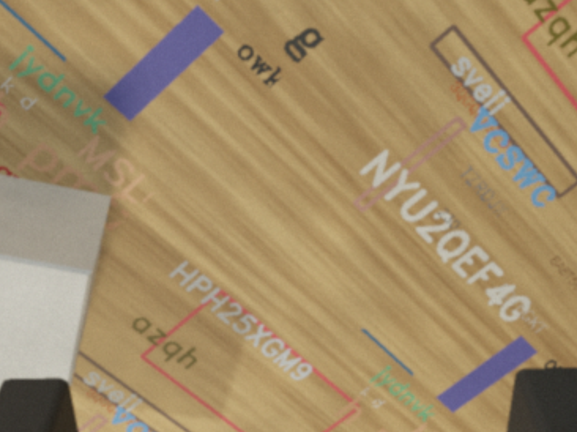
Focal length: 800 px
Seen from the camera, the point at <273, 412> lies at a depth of 29 cm.
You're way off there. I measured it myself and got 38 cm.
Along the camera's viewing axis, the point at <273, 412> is 38 cm out.
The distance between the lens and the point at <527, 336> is 37 cm.
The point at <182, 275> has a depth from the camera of 34 cm.
